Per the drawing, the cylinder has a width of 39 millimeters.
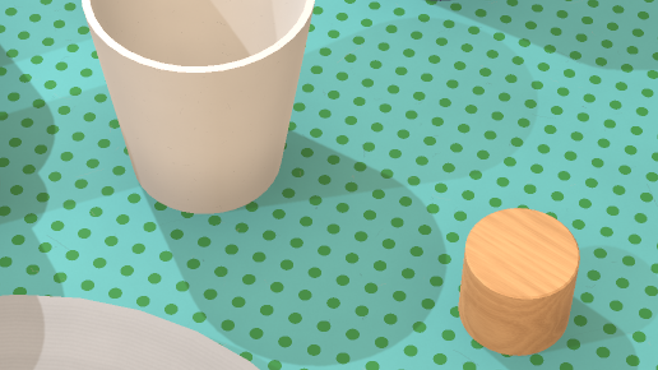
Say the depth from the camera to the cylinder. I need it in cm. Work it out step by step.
True span ≈ 3.9 cm, as given
Opposite edges: (463, 271), (573, 292)
Span in pixels = √((573 - 463)² + (292 - 271)²) = 112 px
Focal length ≈ 1820 px
Depth = focal length · true span / span in pixels = 1820 · 3.9 / 112 = 63.4 cm
